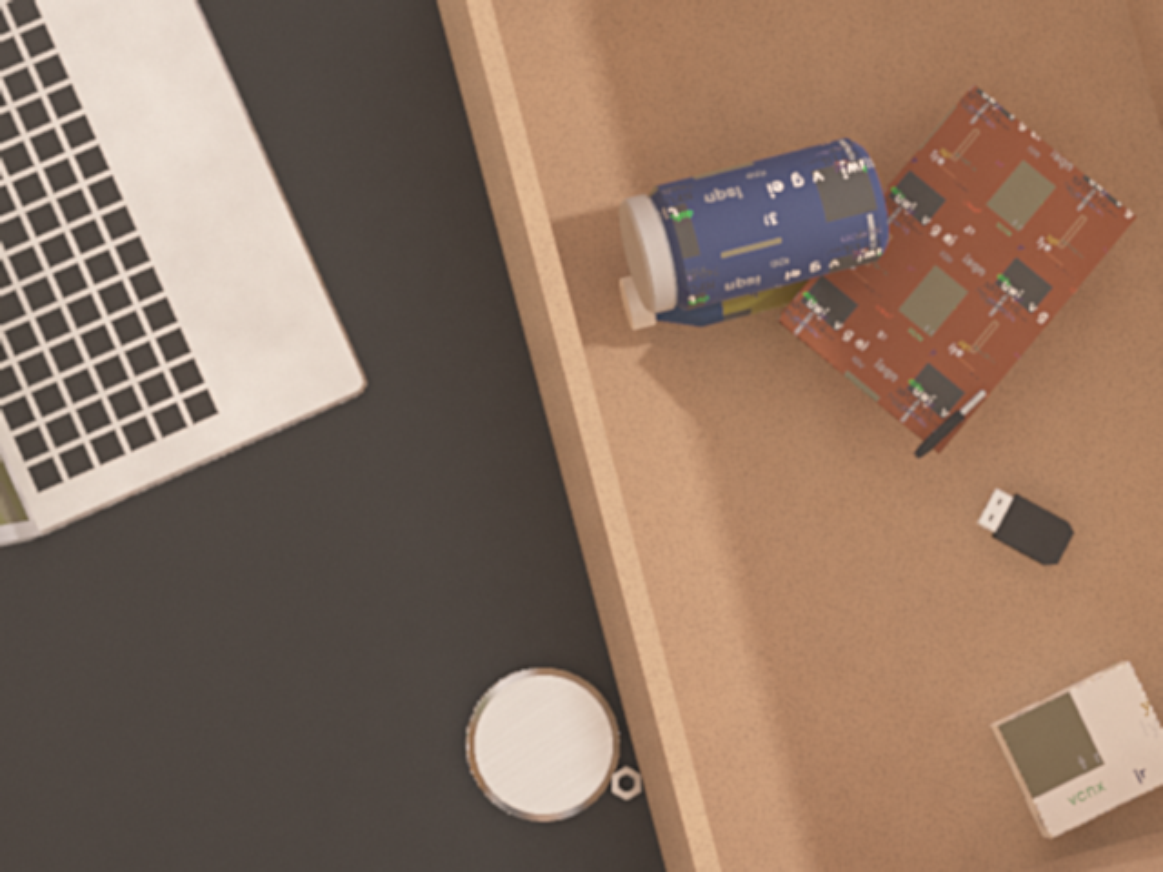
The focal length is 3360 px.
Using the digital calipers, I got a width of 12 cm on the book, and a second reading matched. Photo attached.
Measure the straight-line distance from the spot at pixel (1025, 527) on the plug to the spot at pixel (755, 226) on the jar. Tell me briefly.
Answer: I get 28 cm.
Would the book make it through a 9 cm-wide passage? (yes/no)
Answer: No.
